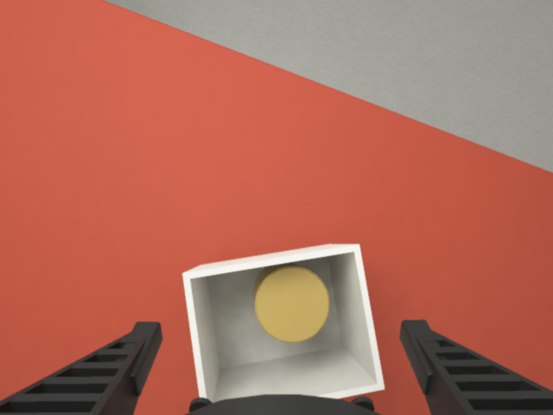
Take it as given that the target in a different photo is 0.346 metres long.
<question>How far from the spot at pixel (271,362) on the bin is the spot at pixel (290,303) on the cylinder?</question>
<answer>0.075 metres</answer>
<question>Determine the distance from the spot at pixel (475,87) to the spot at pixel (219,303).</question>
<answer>1.208 metres</answer>
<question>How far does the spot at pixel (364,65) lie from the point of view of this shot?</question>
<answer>1.169 metres</answer>
